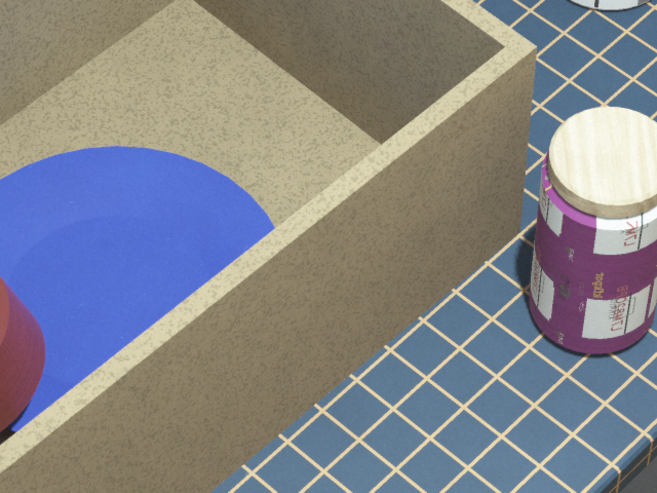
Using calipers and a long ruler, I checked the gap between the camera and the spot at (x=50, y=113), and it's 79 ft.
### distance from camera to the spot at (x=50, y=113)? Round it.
I think there's been a mix-up: it looks like 5 ft, not 79 ft.

